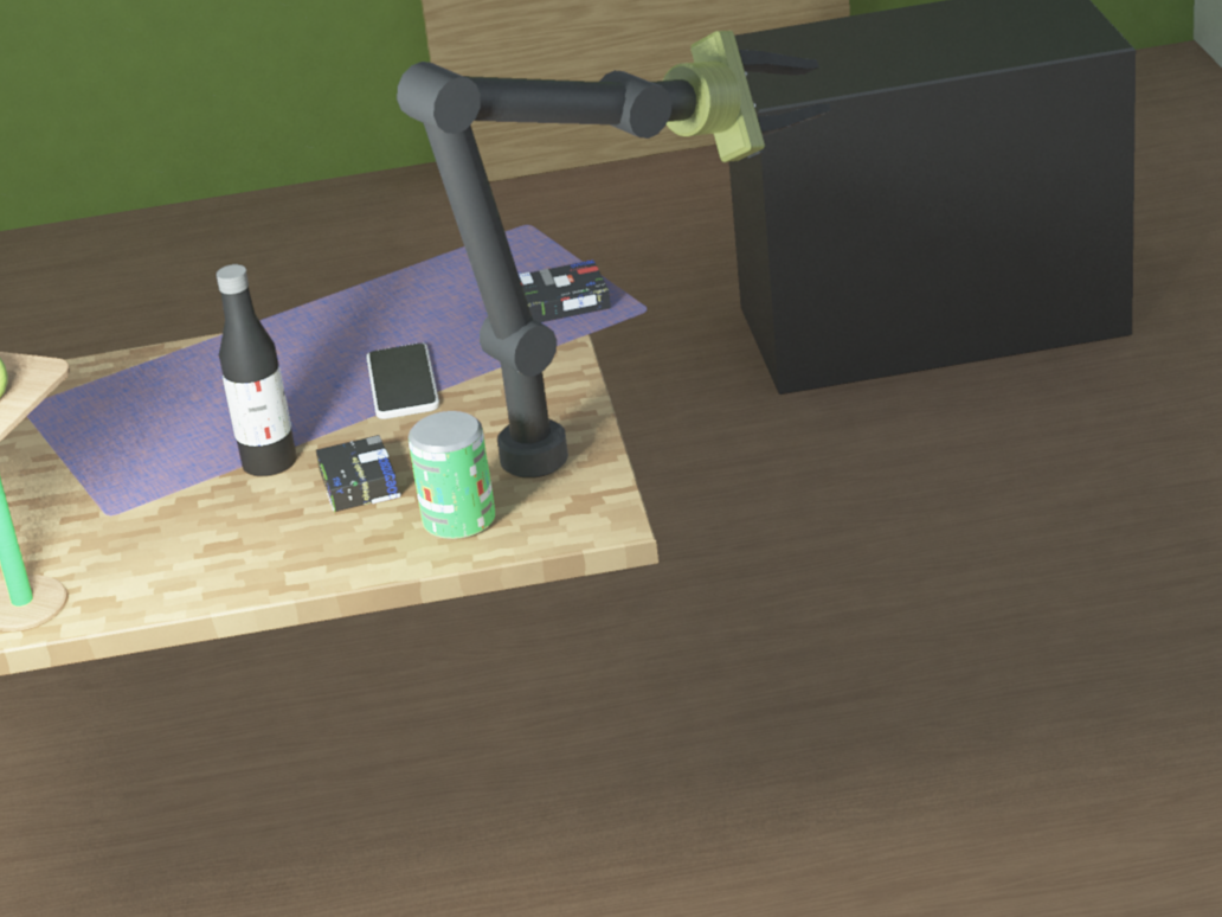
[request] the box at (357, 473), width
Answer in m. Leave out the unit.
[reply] 0.07
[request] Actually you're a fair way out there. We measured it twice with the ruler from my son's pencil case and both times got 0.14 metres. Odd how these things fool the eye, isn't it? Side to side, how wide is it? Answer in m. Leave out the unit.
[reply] 0.14
